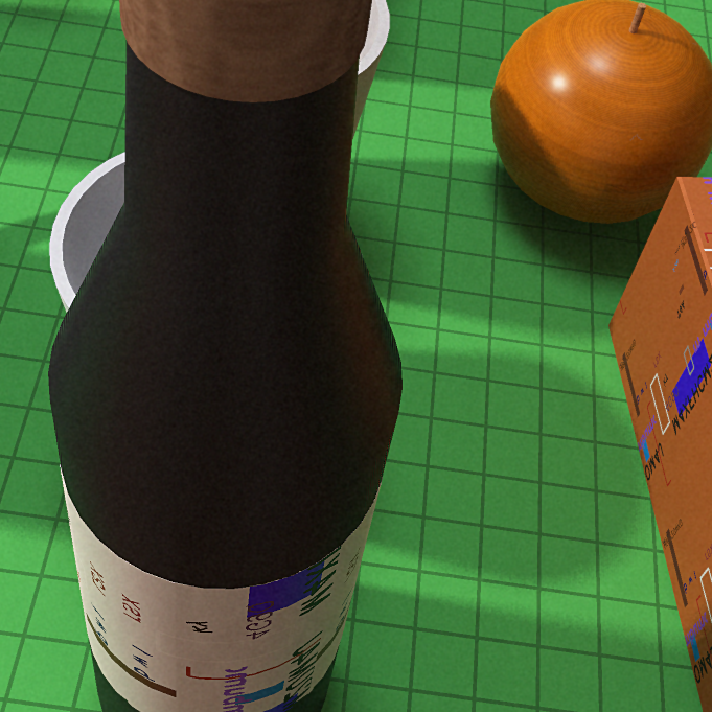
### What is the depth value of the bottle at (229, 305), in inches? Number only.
6.6

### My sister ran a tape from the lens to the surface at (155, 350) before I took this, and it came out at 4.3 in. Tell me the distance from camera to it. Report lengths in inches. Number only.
4.3

